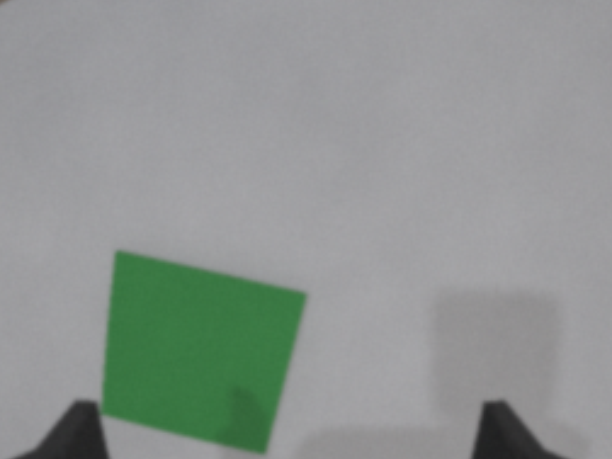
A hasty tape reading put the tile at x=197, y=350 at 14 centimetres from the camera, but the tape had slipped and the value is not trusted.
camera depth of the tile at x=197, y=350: 18.4 centimetres
